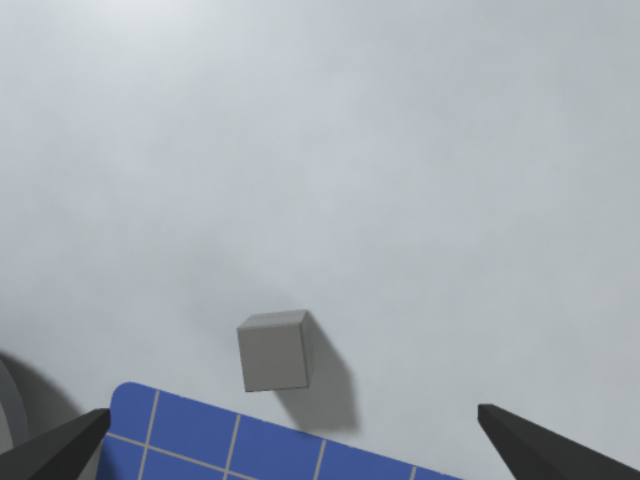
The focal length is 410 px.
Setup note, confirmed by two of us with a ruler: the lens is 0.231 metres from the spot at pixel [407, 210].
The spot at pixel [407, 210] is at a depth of 0.231 metres.
